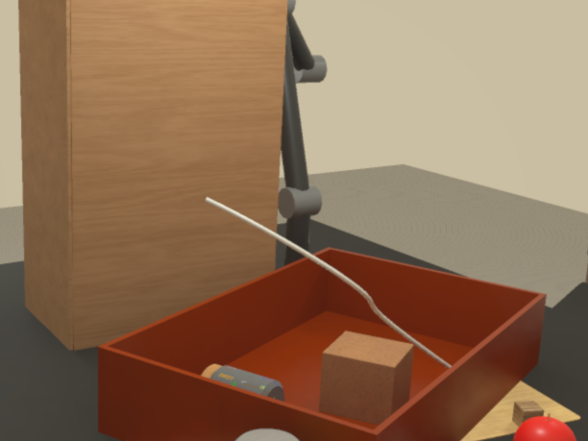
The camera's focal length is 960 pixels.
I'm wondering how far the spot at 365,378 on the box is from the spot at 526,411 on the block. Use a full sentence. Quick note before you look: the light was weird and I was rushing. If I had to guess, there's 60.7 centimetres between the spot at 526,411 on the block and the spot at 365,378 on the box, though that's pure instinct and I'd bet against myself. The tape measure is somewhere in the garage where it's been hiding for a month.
A straight line from the spot at 526,411 on the block to the spot at 365,378 on the box would be 22.6 centimetres long.
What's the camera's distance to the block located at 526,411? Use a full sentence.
The range from the camera to the block located at 526,411 is 131.8 centimetres.
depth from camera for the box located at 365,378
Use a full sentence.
The distance between the lens and the box located at 365,378 is 130.8 centimetres.
